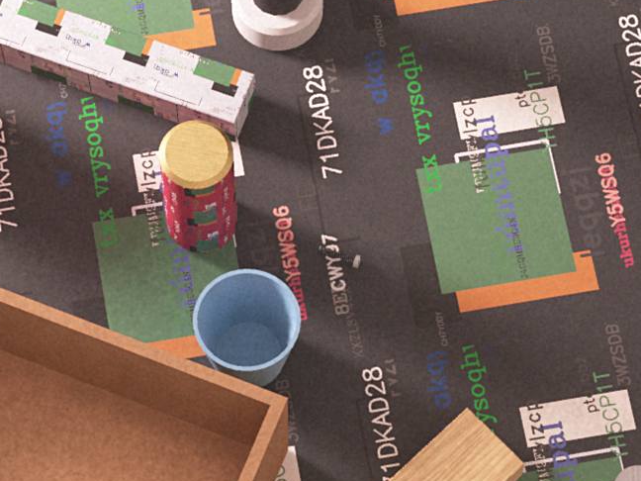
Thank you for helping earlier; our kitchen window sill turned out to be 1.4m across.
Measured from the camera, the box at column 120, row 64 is 2.1m away.
